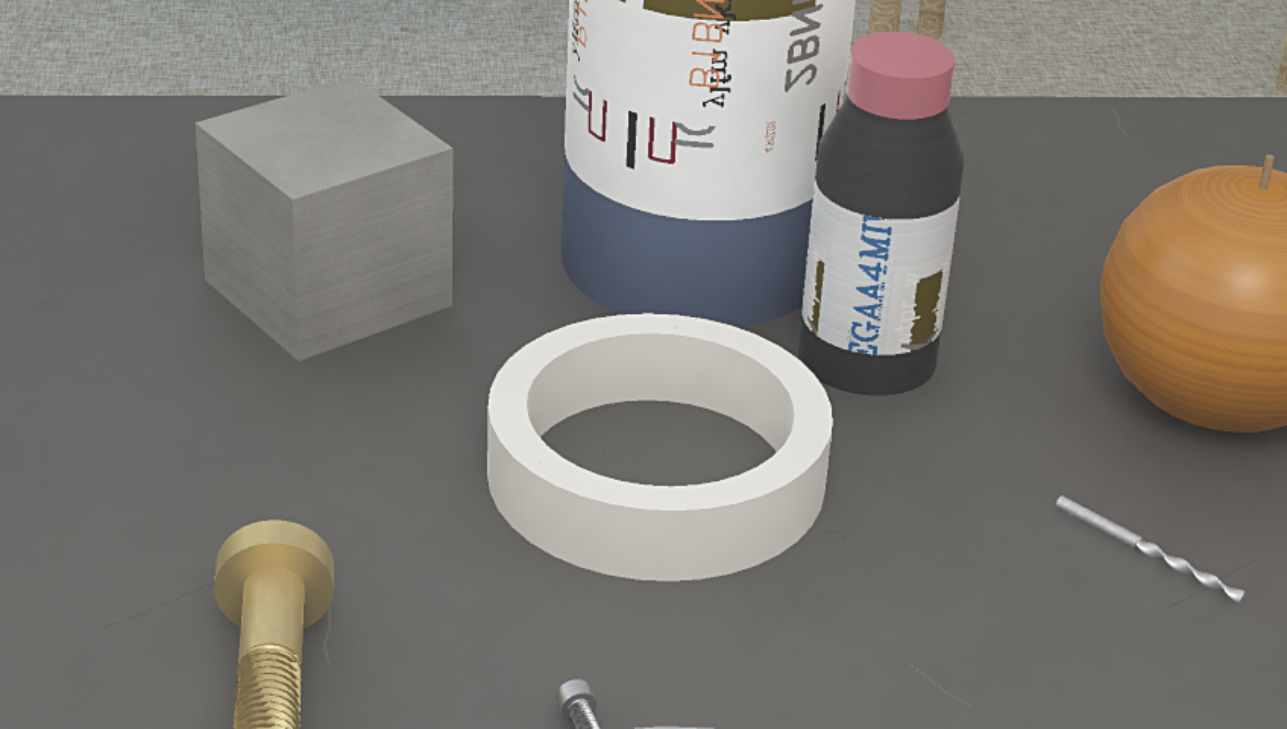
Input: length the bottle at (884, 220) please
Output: It comes to about 11.1 centimeters.
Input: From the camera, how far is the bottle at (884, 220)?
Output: Somewhere near 70 centimeters.
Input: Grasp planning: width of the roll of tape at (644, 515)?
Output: I'd estimate 9.5 centimeters.
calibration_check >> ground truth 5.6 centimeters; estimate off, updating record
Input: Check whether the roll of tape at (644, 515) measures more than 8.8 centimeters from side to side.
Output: No.
